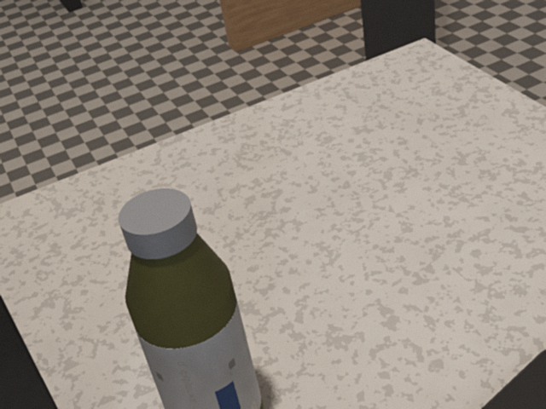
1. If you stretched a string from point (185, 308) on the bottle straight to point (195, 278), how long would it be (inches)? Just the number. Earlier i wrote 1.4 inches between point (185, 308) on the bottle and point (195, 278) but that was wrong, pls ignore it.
0.5
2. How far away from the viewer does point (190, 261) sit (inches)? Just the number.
12.8
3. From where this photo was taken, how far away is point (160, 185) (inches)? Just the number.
23
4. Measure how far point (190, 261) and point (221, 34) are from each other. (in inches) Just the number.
88.3
